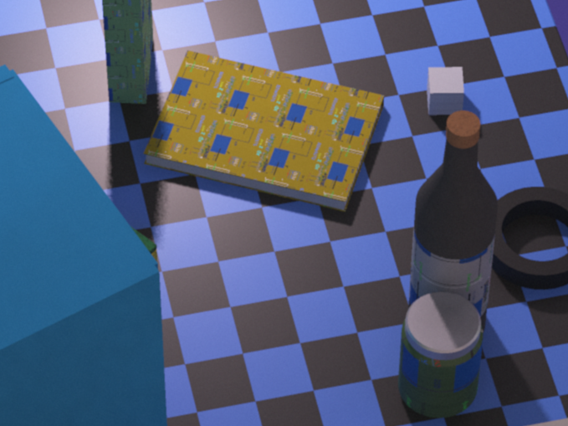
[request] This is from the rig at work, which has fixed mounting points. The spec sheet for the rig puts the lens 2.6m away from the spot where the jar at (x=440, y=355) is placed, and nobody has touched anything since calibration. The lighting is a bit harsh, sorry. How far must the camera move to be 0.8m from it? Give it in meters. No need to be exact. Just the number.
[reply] 1.8
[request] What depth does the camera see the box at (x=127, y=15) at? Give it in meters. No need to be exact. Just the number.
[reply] 2.8
